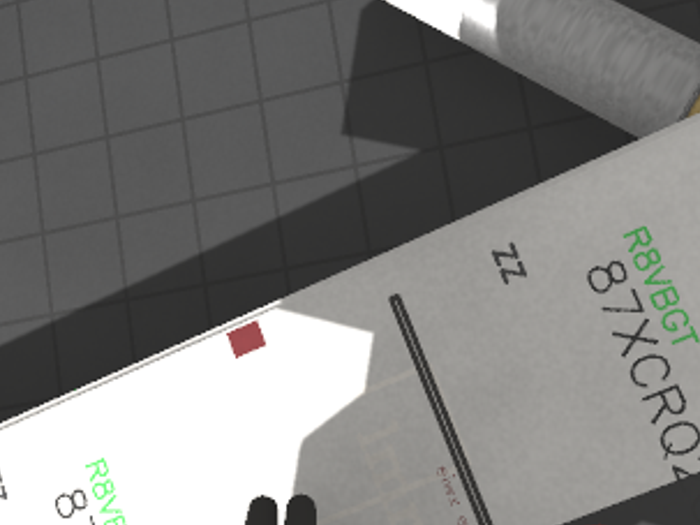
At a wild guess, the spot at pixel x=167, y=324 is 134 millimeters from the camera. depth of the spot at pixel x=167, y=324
~163 millimeters
